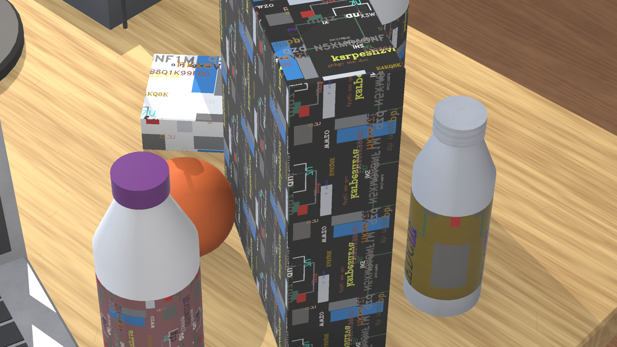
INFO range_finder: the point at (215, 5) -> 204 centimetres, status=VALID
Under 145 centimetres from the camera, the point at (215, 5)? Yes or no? no
